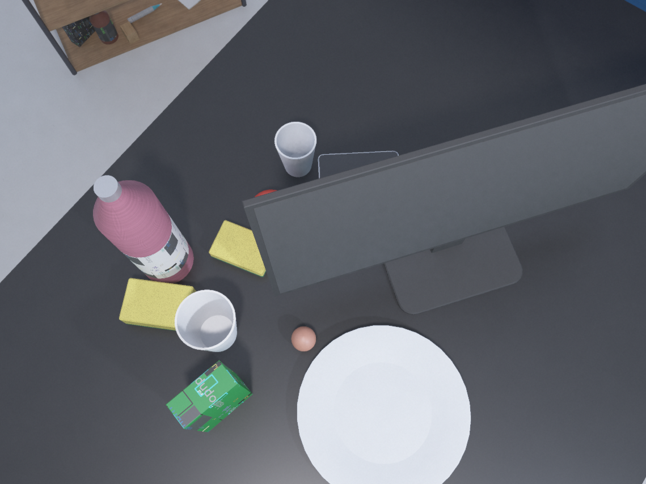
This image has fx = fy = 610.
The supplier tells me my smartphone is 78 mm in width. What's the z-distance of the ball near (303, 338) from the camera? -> 967 mm
